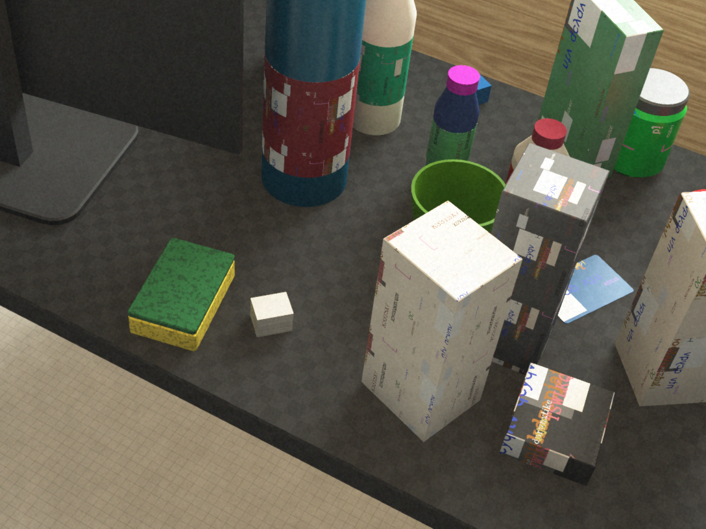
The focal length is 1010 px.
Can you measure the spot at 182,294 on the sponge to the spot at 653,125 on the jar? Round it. approx. 0.5 meters
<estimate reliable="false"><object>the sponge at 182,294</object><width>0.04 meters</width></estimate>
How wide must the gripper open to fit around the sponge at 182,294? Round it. approx. 0.07 meters
